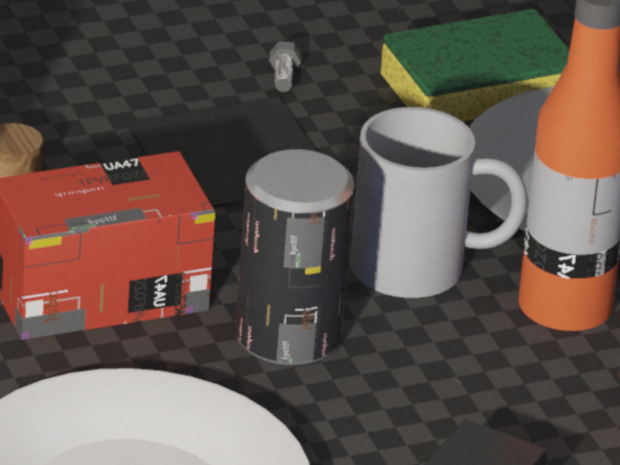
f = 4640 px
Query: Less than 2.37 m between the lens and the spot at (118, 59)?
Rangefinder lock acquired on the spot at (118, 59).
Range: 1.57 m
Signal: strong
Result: yes
